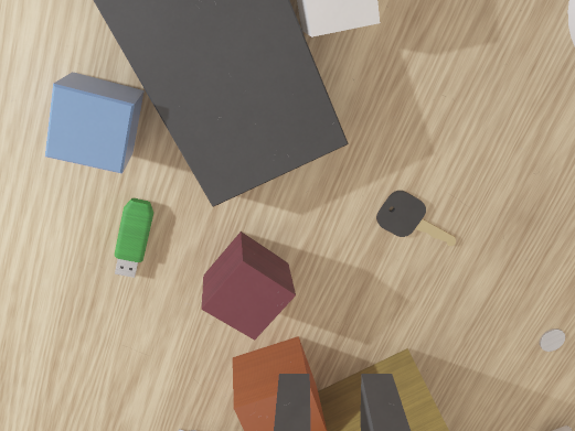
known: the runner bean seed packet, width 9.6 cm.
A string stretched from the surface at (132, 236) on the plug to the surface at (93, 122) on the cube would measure 8 cm.
